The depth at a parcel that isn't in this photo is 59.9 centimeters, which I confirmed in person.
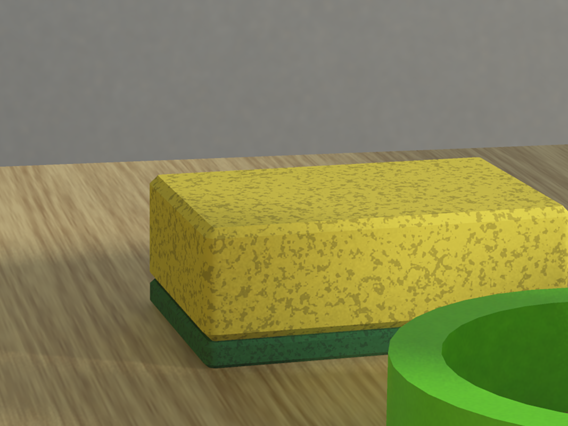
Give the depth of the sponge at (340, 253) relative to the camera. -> 49.7 centimeters
